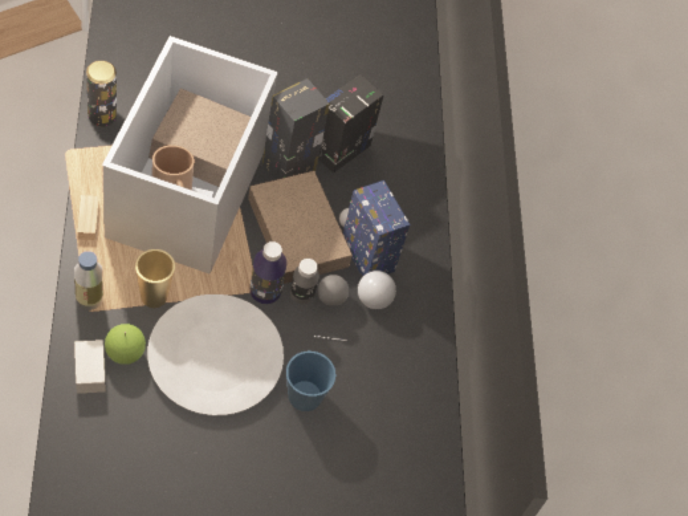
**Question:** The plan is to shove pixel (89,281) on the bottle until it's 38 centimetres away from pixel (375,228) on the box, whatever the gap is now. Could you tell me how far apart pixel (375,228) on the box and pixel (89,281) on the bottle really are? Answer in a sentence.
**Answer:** The 3D distance between pixel (375,228) on the box and pixel (89,281) on the bottle comes to 49 centimetres.

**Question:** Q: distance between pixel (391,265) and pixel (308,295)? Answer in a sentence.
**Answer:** Measured in 3D, the distance from pixel (391,265) to pixel (308,295) is 17 centimetres.

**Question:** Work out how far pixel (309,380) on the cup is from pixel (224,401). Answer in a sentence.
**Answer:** A straight line from pixel (309,380) on the cup to pixel (224,401) would be 15 centimetres long.

